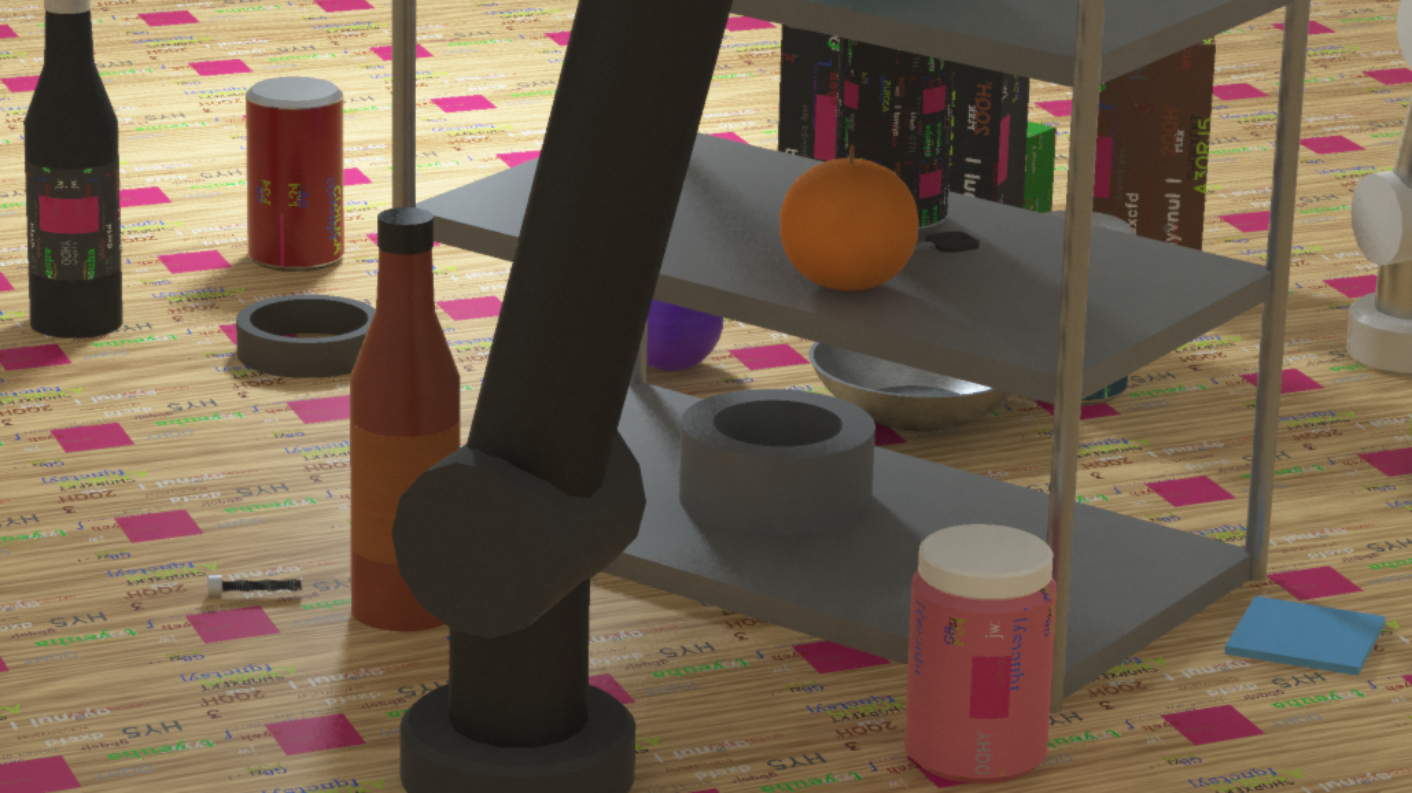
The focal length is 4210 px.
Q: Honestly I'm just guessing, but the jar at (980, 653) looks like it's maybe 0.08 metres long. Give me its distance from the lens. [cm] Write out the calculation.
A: Actual size ≈ 13.2 cm
Edge pixels: (975, 783), (987, 525)
Apparent size = √((987 - 975)² + (783 - 525)²) = 258 px
Depth = focal length · actual size / apparent size = 4210 · 13.2 / 258 = 215.4 cm
